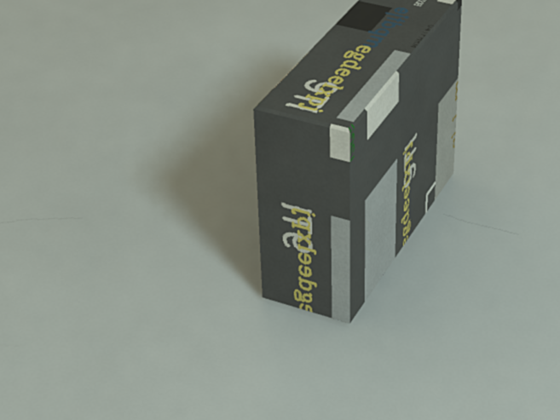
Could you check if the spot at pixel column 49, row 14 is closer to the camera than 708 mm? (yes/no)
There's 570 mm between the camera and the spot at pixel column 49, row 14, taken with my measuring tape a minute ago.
Yes.
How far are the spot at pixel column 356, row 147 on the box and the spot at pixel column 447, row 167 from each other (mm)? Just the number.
91
